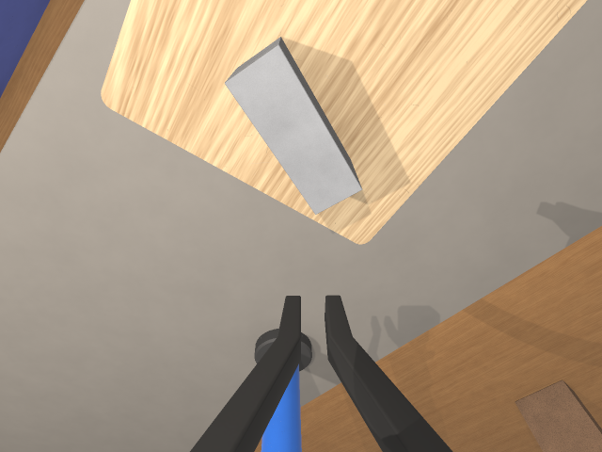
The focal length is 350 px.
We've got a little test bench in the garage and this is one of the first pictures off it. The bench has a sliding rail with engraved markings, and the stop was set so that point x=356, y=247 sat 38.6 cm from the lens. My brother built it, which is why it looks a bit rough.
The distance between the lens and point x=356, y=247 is 38.6 cm.
